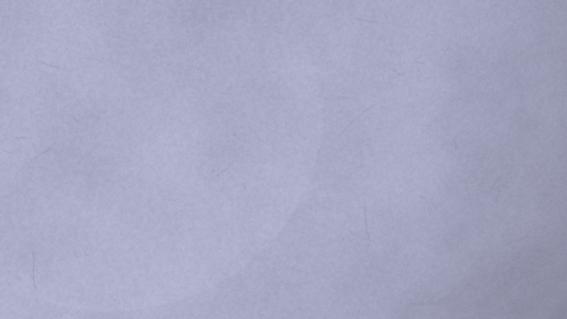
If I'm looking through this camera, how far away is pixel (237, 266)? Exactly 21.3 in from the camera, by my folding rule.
21.3 in.

